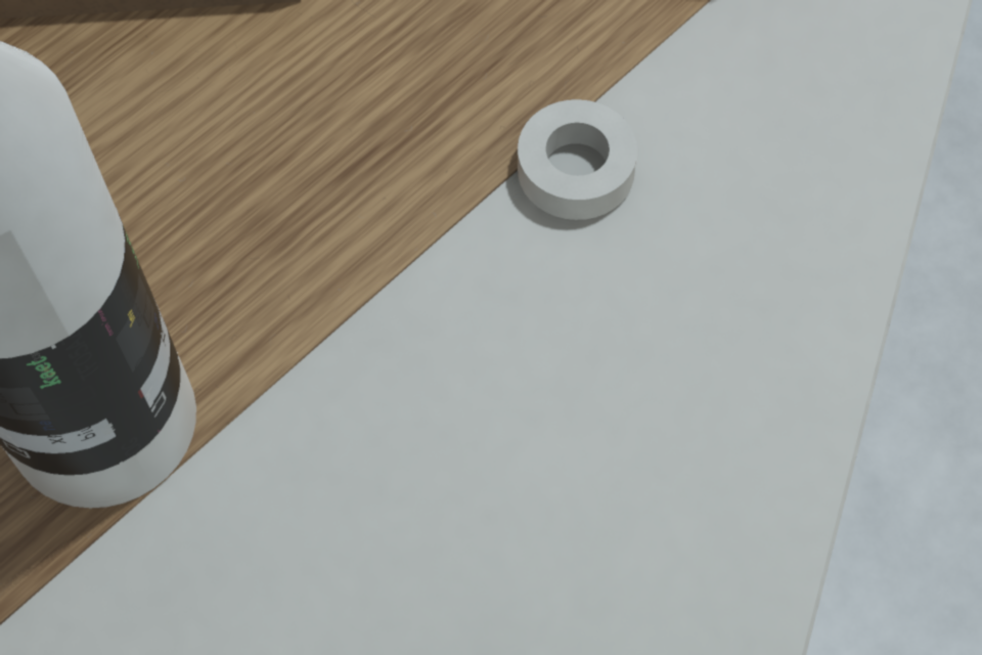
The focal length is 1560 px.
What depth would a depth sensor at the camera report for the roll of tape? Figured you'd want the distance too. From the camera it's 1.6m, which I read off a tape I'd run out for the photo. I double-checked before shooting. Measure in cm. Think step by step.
Distance = 160.0 cm, as given
No estimate is needed, so the answer is 160.0 cm.
